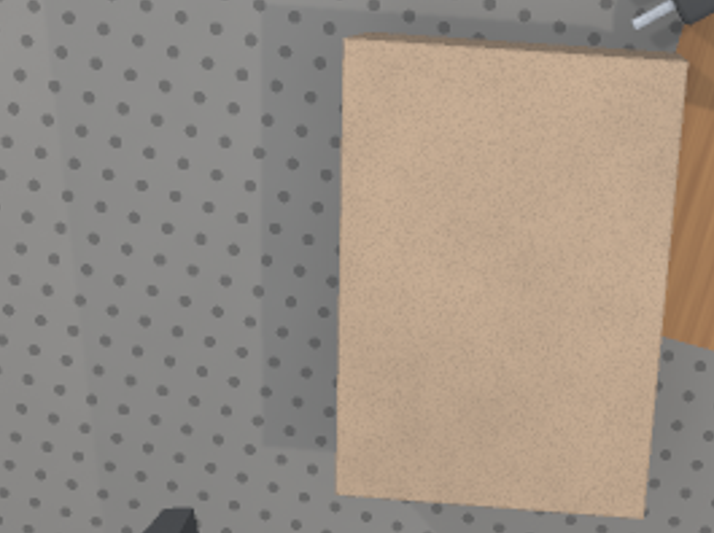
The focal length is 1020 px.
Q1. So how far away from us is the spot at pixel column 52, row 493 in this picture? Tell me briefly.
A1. About 20.6 in.

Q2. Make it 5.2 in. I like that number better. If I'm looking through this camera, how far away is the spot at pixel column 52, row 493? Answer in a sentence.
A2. It's 20.6 in away.

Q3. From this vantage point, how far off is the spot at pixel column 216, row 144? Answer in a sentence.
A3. I'd say 18 in.

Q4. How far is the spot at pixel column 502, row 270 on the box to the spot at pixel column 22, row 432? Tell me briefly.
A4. Just about 9.9 in.

